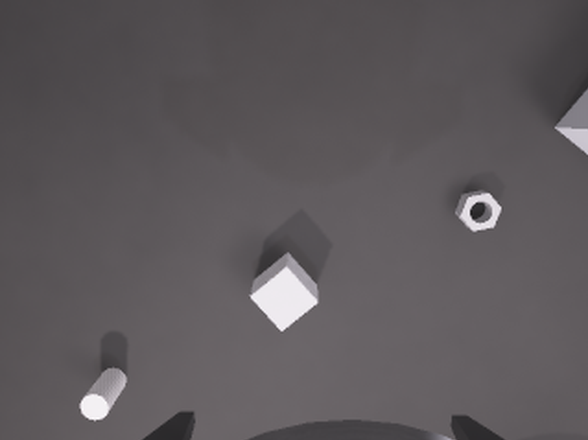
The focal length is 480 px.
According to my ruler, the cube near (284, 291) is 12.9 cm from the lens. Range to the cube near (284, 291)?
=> Measured from the camera, the cube near (284, 291) is 12.9 cm away.
